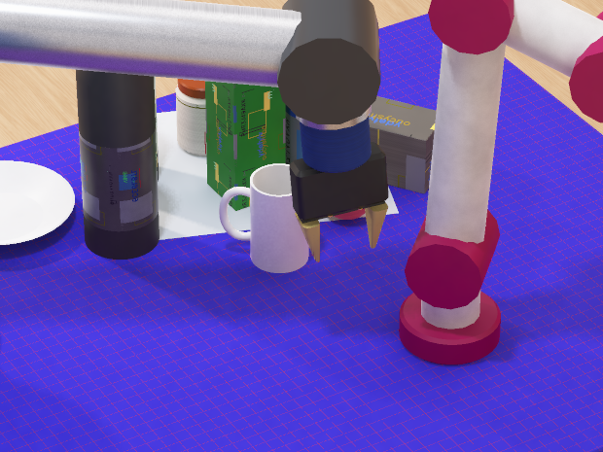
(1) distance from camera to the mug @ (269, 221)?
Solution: 3.14 m
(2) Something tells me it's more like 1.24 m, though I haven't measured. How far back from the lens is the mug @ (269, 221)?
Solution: 3.14 m
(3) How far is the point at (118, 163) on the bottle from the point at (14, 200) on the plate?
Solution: 0.22 m
